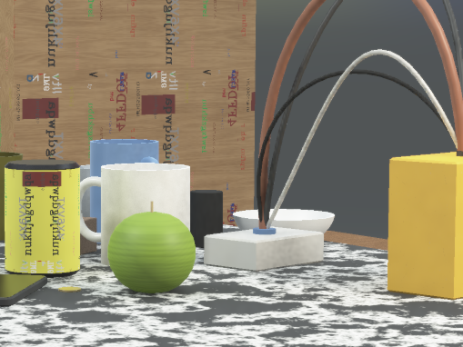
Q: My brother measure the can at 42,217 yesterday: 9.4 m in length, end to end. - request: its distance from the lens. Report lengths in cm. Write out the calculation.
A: 9.4 m can't be right, so I'll go by the picture.
Actual size ≈ 11.1 cm
Edge pixels: (42, 160), (42, 274)
Size in the image = 274 - 160 = 114 px
Focal length ≈ 1800 px
Depth = focal length × actual size / size in the image = 1800 × 11.1 / 114 = 175.3 cm
